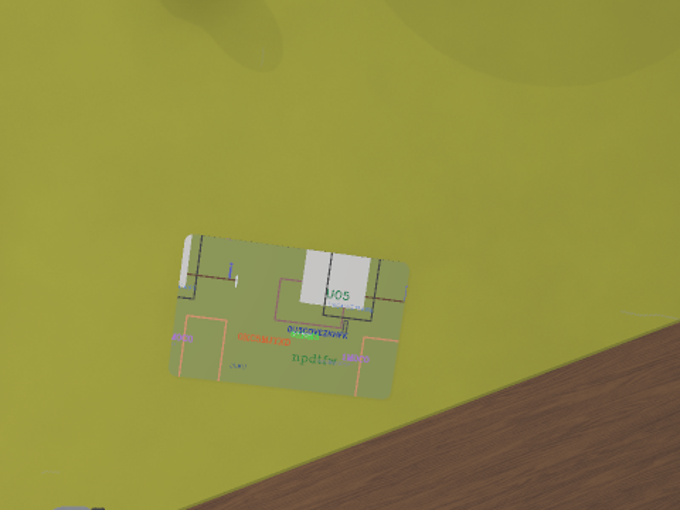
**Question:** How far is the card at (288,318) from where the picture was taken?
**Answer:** Approximately 0.255 meters.

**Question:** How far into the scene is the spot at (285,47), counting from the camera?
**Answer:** The camera is 0.247 meters from the spot at (285,47).

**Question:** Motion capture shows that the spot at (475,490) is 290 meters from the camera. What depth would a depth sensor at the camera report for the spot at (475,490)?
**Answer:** That 290 meters doesn't fit this picture. I'd estimate 1.033 meters.

